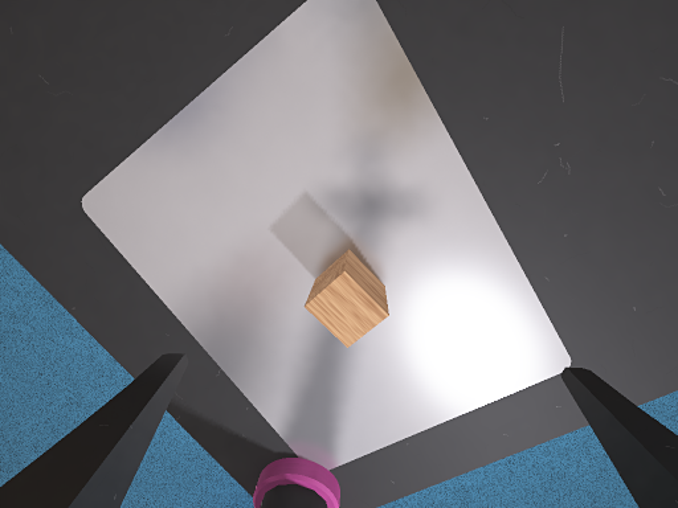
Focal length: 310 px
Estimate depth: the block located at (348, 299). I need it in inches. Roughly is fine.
approximately 8 in

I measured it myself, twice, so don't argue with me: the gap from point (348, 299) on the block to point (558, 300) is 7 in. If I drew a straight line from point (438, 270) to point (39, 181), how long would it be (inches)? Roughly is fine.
approximately 13 in

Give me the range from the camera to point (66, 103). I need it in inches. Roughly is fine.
approximately 9 in

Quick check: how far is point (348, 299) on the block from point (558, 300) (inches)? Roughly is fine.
7 in

